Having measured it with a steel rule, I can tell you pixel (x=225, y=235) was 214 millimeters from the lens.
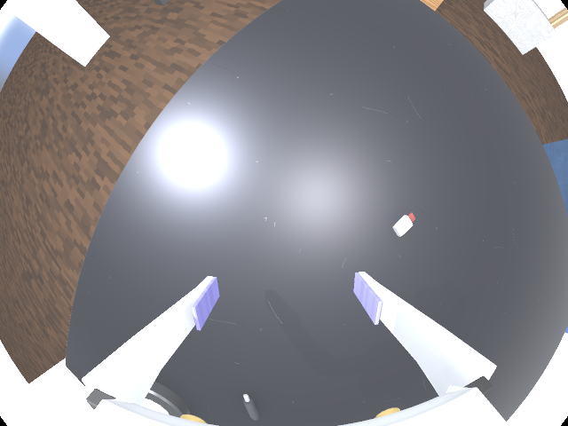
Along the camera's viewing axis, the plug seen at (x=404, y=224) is 210 millimeters out.
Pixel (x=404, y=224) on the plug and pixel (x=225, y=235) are 189 millimeters apart.
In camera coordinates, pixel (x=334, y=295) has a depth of 217 millimeters.
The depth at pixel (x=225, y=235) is 214 millimeters.
